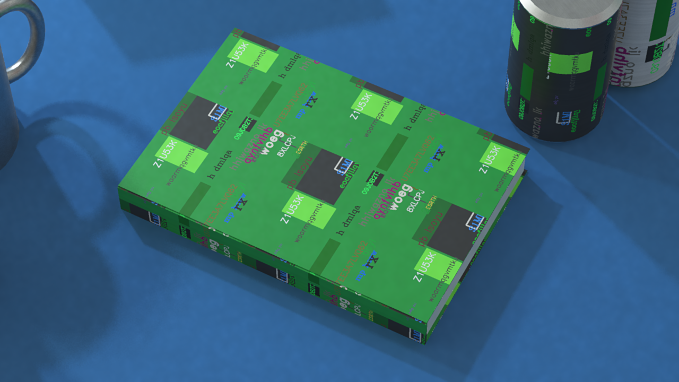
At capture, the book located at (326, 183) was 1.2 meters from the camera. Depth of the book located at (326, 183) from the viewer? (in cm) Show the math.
Distance = 120.0 cm (from the question)
Answer: 120.0 cm
